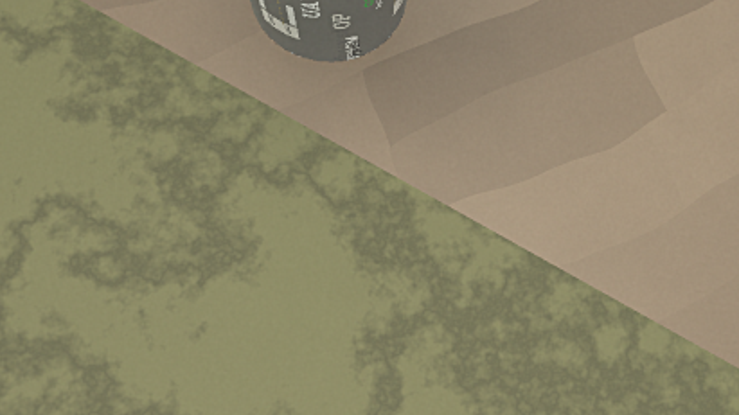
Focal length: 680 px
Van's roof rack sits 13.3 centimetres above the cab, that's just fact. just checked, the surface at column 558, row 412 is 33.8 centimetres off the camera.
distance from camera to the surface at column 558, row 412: 33.8 centimetres
